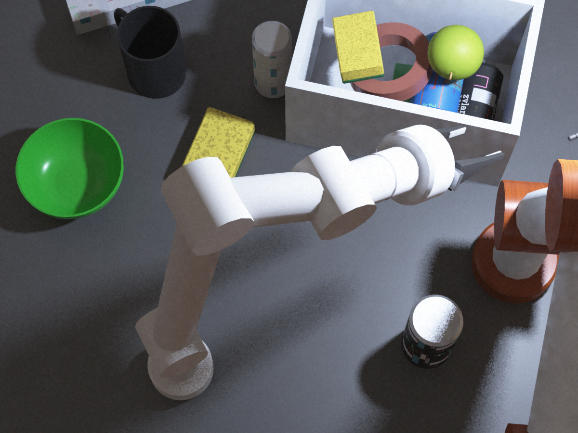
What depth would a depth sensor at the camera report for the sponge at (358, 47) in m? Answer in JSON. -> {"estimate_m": 1.61}
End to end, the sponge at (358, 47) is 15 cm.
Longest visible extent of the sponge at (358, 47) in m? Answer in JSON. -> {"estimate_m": 0.15}
